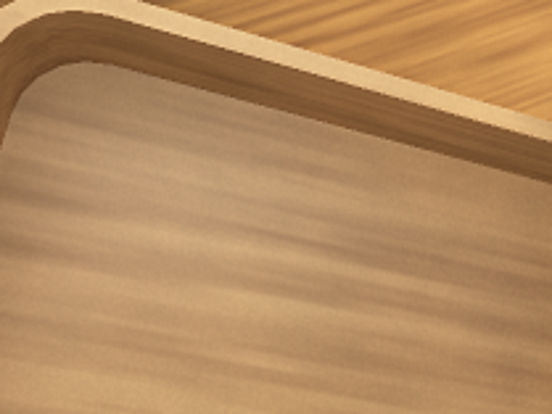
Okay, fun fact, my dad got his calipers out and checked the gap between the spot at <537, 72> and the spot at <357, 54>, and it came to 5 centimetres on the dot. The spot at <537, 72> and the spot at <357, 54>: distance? 5 centimetres.
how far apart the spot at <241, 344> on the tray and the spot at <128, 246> 3.4 centimetres.
